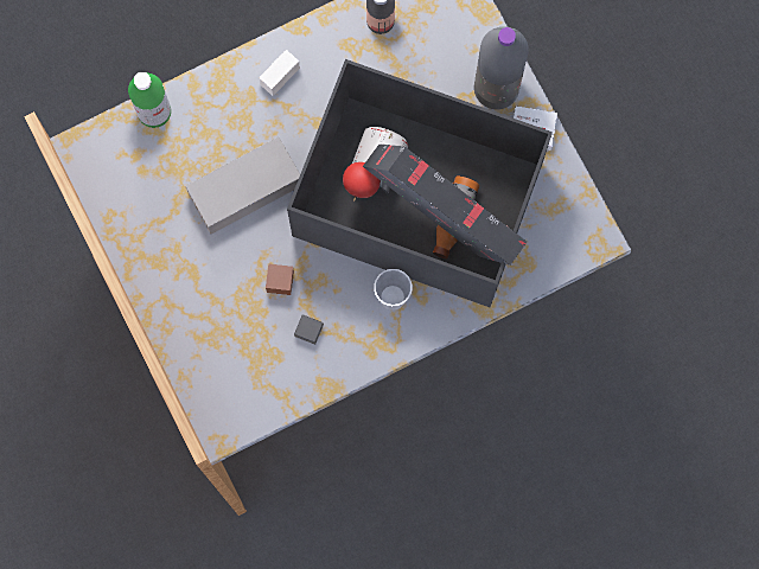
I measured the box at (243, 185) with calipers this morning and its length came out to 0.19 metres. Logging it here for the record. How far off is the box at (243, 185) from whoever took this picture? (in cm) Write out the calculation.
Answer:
Physical size = 19.0 cm (given)
Edges: (197, 210), (291, 160)
Size in pixels = √((291 − 197)² + (210 − 160)²) = 106 px
Focal length ≈ 1950 px
Depth = focal length × physical size / size in pixels = 1950 × 19.0 / 106 = 349.5 cm
